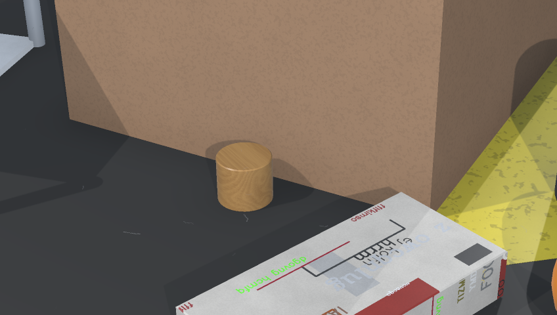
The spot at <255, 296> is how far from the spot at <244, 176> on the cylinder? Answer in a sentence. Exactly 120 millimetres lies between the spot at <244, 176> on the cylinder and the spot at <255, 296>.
The Euclidean distance from the spot at <244, 176> on the cylinder to the spot at <255, 296> measures 120 millimetres.

